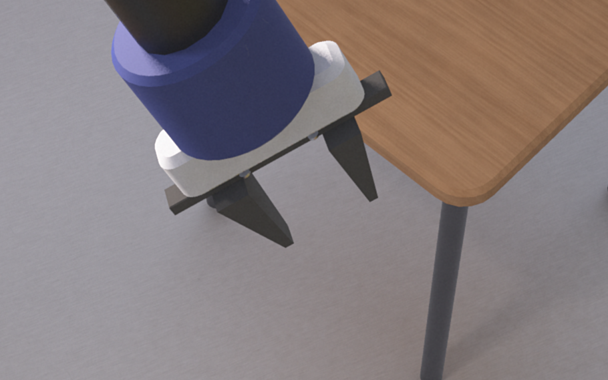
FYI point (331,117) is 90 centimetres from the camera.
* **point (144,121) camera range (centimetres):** 295.2
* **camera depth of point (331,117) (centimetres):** 90
